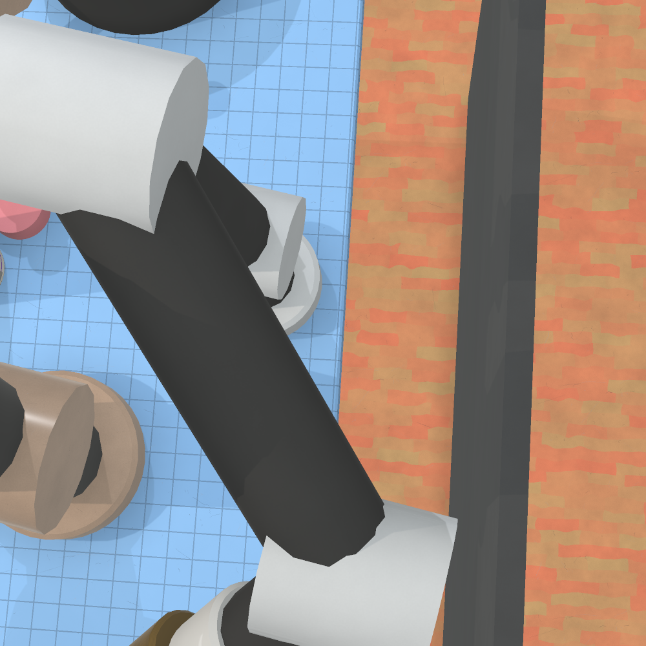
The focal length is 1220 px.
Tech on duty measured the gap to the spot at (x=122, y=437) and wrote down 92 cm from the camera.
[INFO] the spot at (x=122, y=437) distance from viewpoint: 92 cm.
